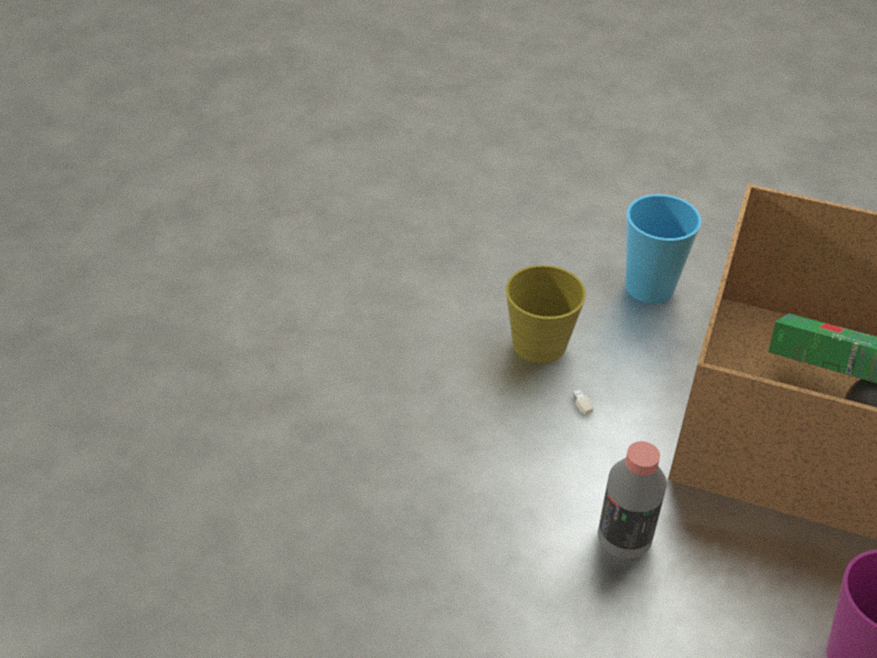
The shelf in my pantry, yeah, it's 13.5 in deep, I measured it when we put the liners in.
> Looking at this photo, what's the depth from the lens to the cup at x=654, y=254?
50.8 in
